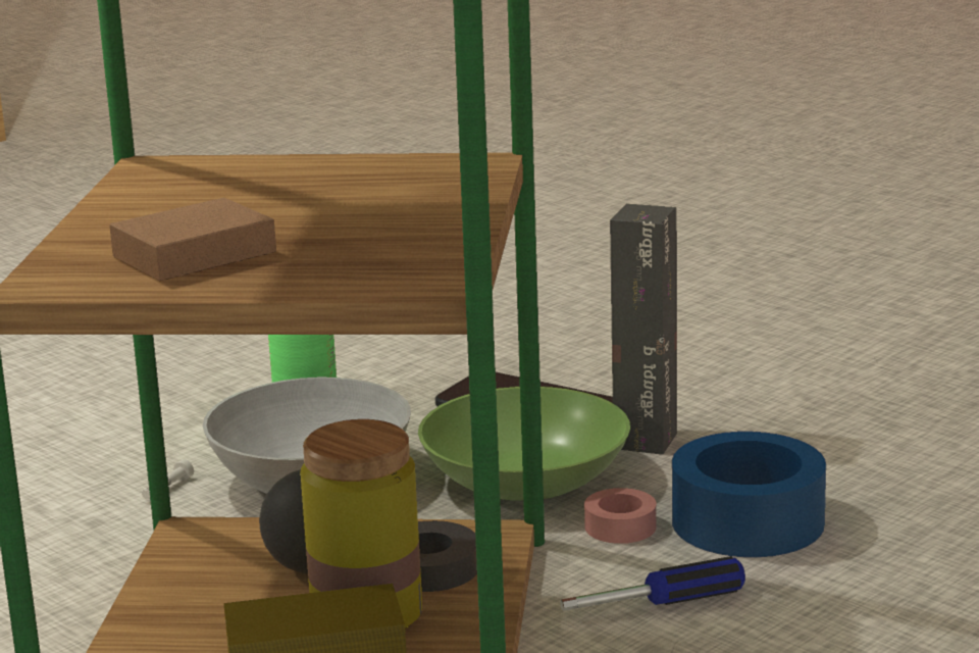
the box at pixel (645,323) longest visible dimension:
19 cm.
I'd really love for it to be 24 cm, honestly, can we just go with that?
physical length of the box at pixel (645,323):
19 cm.
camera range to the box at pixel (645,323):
151 cm.
